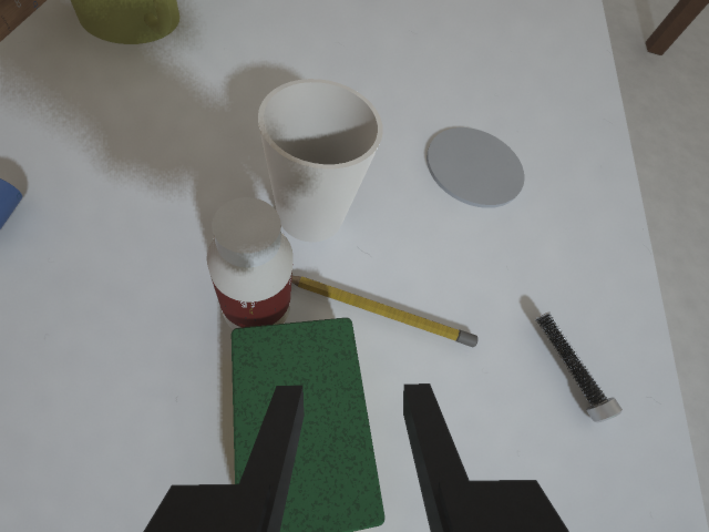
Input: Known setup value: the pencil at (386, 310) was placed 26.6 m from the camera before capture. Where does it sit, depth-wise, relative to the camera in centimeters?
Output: 26.6 m can't be right. It looks like about 26.6 centimetres.
